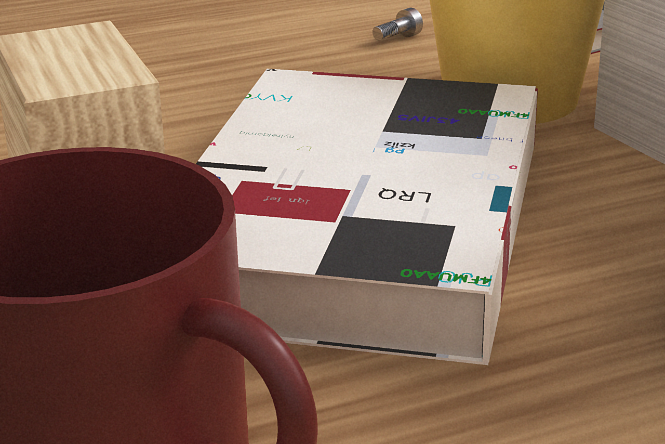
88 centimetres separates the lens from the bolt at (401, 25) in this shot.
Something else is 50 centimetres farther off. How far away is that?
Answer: 138 centimetres
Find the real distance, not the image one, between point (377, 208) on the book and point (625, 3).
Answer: 21.2 centimetres
